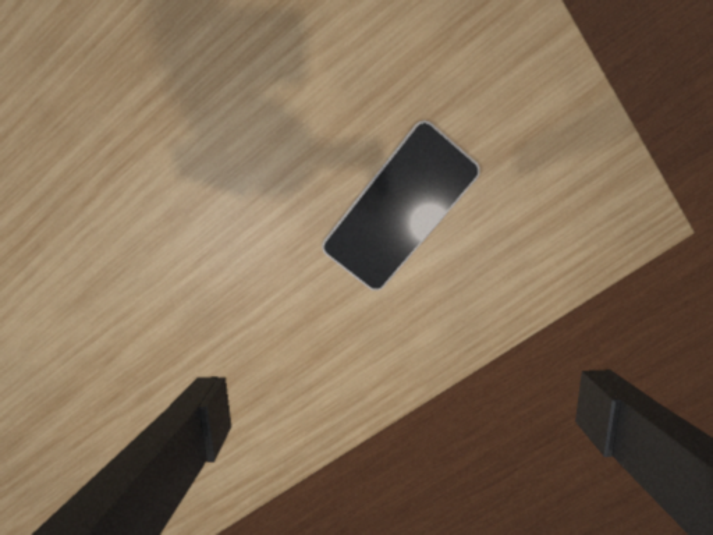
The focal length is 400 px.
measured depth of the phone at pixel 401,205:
37.7 cm
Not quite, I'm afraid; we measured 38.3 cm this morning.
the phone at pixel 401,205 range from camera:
38.3 cm
